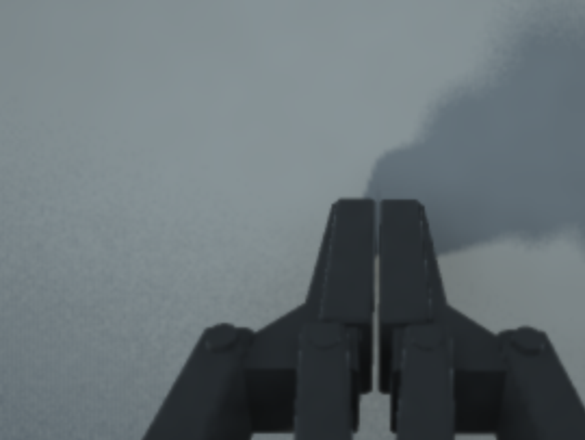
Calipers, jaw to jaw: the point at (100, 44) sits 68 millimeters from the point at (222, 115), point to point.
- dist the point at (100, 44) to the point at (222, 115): 68 millimeters.
